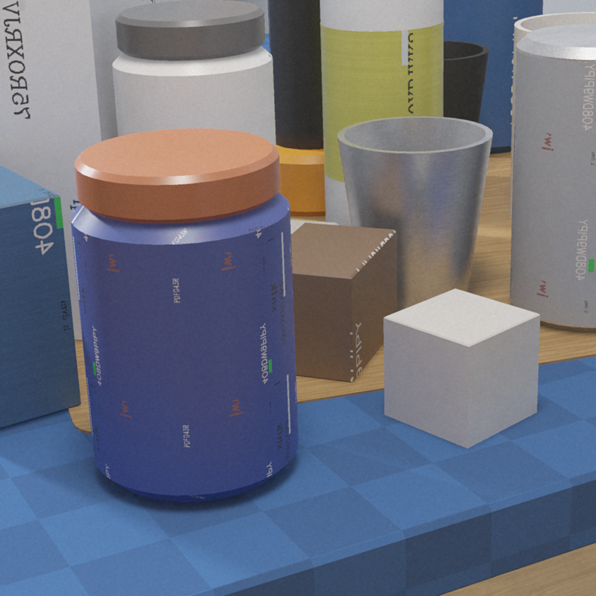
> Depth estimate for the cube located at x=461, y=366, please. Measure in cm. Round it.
46
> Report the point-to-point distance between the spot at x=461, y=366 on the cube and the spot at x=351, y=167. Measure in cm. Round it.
14
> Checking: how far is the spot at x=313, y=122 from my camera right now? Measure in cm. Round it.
73
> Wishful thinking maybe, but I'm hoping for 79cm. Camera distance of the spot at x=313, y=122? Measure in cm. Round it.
73
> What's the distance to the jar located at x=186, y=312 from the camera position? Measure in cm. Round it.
41
